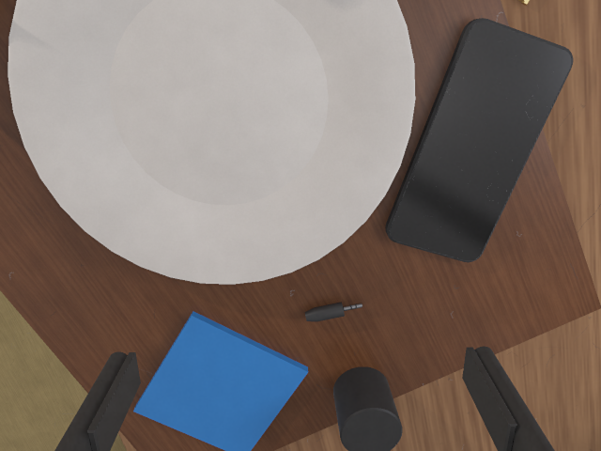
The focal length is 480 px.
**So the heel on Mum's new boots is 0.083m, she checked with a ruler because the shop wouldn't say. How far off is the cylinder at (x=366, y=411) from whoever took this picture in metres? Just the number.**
0.323

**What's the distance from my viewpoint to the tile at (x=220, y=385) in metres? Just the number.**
0.36

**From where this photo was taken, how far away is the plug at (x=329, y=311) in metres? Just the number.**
0.338

